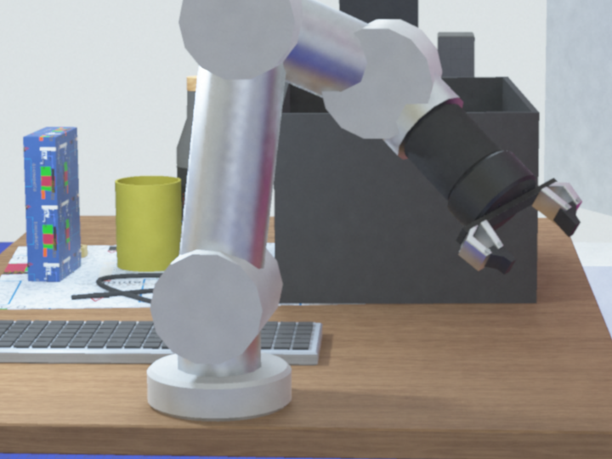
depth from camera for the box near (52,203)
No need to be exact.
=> approx. 7 feet
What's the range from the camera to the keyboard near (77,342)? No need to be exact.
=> approx. 6 feet
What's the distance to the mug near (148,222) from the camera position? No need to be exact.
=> approx. 8 feet
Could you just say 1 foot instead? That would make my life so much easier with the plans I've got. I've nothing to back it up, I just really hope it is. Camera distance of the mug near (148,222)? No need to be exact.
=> approx. 8 feet
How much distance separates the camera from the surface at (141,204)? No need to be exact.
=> approx. 7 feet
